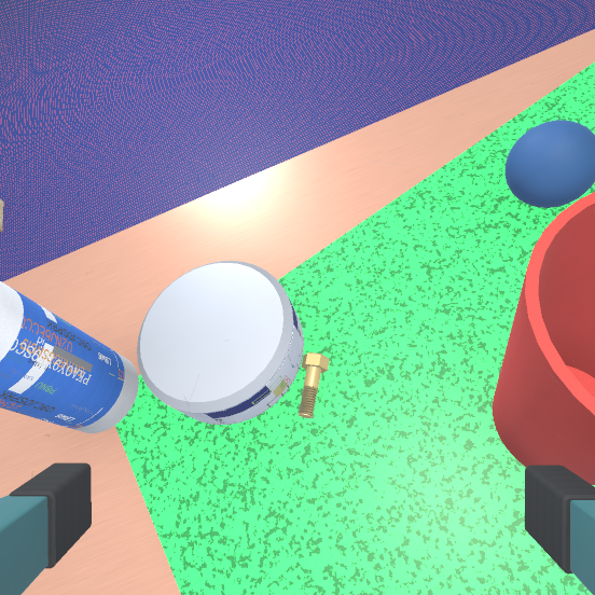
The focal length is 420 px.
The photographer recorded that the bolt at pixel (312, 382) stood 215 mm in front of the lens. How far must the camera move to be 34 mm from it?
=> 181 mm.
